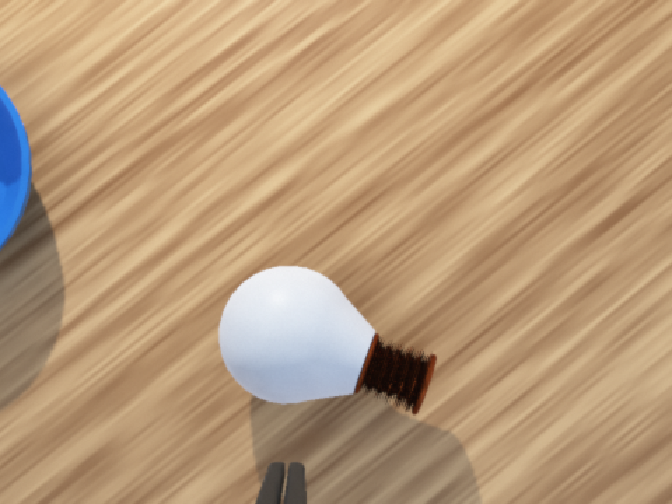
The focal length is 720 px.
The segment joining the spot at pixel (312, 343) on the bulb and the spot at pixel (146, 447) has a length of 10.3 cm.
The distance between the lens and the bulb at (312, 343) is 26.2 cm.
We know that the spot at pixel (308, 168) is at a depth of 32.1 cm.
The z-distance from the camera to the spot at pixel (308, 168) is 32.1 cm.
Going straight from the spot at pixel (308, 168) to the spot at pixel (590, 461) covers 17.4 cm.
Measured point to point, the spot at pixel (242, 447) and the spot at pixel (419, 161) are 14.6 cm apart.
